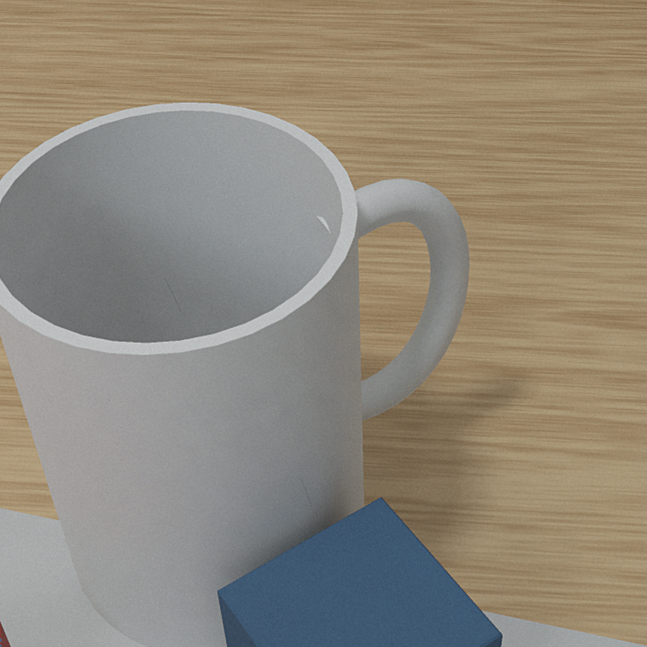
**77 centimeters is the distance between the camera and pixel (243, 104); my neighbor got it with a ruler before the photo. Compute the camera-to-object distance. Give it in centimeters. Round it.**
The depth is 77 centimeters.

